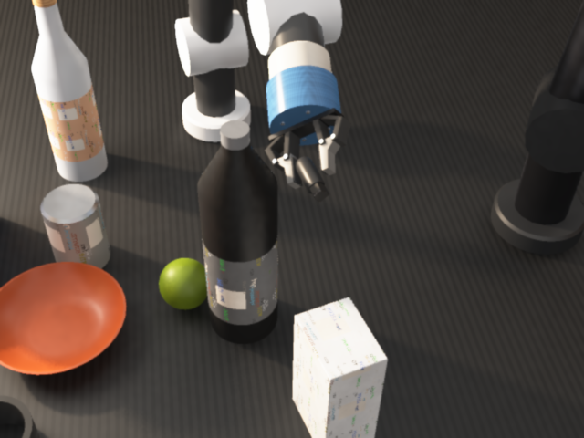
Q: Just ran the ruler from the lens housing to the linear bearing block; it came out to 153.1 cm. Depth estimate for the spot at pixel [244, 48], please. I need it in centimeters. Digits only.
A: 118.3
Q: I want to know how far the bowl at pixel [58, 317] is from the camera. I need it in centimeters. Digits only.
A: 101.7
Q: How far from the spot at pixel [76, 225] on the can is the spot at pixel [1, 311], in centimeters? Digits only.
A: 14.5
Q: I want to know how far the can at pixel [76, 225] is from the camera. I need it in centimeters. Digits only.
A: 100
